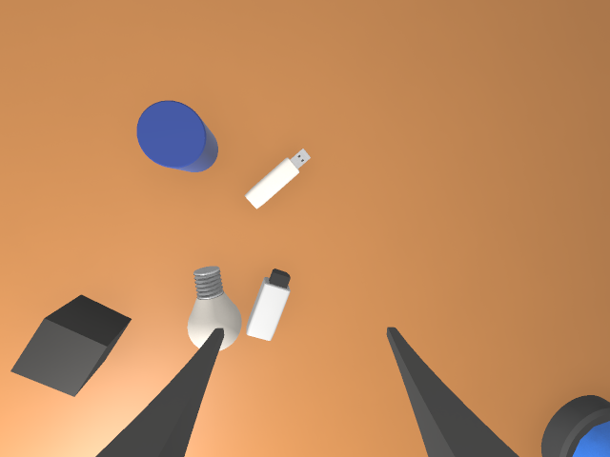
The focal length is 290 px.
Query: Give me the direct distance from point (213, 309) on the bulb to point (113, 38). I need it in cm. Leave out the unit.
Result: 17.5
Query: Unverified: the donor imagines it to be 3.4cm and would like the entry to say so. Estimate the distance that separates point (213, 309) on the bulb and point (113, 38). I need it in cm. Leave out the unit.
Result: 17.5
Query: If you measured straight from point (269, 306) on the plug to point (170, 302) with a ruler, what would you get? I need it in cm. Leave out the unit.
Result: 7
